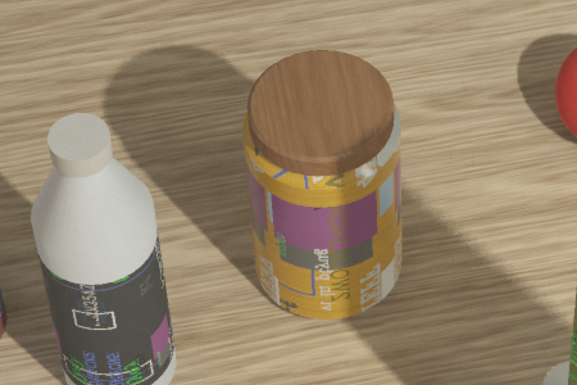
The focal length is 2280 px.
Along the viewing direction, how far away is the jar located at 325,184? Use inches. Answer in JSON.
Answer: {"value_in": 46.3}
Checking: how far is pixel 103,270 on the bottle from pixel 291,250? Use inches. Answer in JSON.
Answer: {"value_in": 4.9}
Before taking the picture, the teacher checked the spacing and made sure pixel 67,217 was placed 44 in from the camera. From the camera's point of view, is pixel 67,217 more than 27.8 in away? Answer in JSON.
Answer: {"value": true}
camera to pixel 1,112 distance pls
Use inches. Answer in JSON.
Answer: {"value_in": 53.8}
